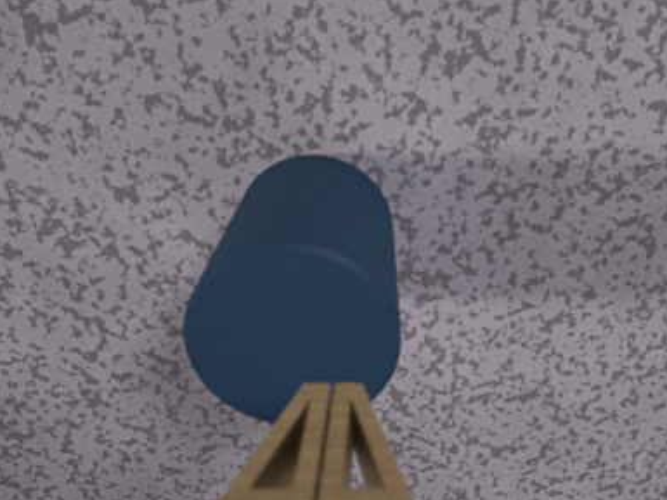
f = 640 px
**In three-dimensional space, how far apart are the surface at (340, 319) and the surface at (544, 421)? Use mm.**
About 123 mm.

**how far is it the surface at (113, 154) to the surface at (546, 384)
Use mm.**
About 155 mm.

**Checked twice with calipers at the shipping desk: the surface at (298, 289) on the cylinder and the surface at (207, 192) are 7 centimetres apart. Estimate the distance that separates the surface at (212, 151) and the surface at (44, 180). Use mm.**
About 48 mm.

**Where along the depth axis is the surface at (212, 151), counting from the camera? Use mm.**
About 180 mm.

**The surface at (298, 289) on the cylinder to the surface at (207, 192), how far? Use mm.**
70 mm.

